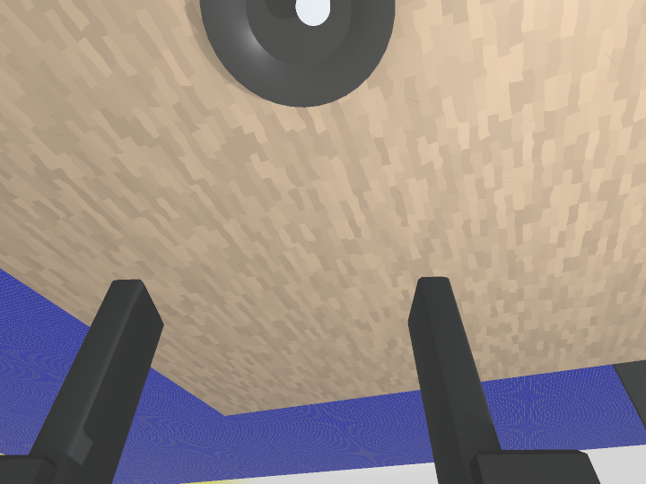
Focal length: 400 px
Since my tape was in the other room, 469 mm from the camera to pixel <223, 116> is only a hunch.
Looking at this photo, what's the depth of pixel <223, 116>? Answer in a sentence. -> Pixel <223, 116> is at a depth of 371 mm.
